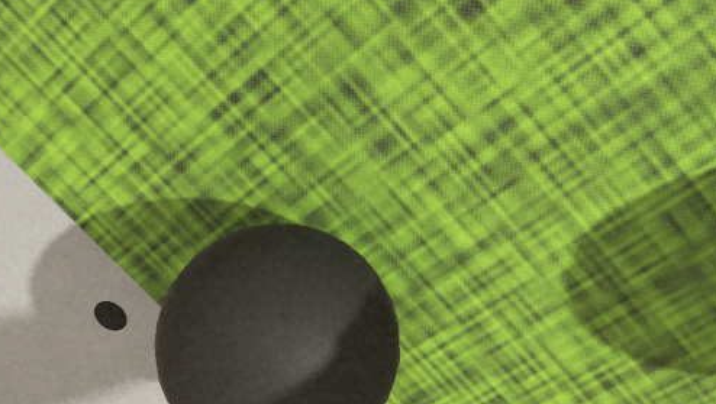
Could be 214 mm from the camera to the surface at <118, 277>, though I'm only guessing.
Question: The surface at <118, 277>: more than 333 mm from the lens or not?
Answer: no

